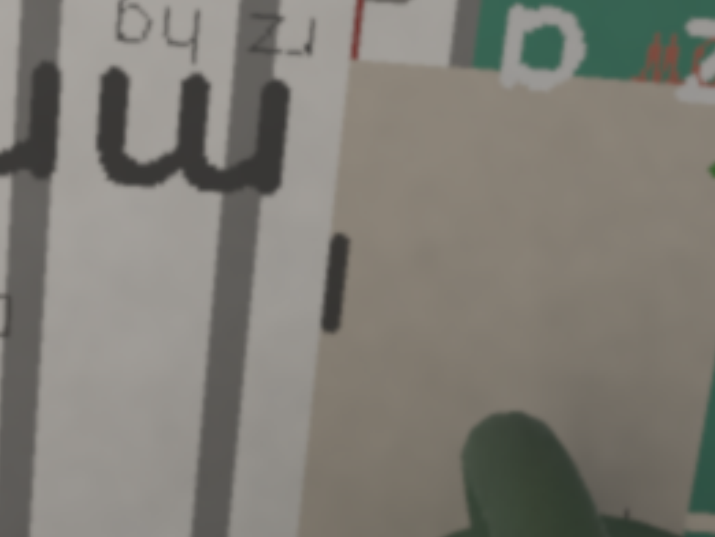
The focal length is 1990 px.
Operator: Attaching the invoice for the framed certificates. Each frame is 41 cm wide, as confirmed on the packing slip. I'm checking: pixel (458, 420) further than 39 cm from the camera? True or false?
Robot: False
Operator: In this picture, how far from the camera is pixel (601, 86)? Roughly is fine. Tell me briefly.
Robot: 24 cm or so.
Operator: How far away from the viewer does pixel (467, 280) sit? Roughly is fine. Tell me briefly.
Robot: Around 24 cm.
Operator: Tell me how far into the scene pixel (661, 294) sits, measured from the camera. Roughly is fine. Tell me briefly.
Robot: I'd estimate 25 cm.
